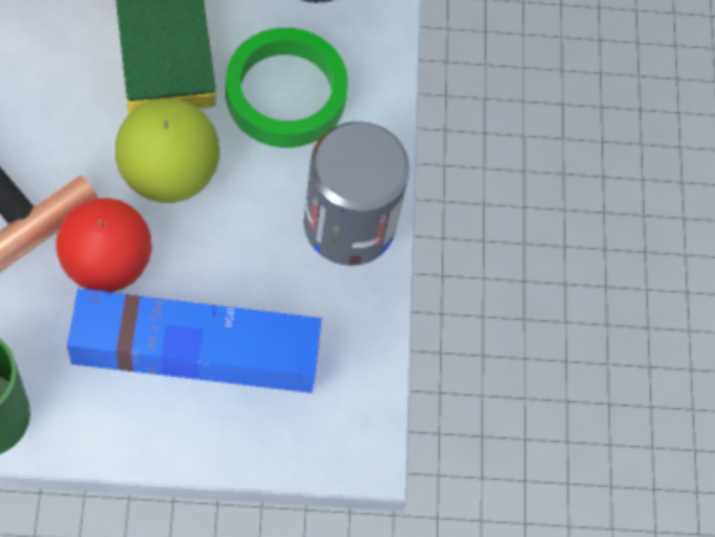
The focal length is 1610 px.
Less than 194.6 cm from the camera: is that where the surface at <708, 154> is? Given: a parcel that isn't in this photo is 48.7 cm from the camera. nope
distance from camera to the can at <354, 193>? 117.9 cm
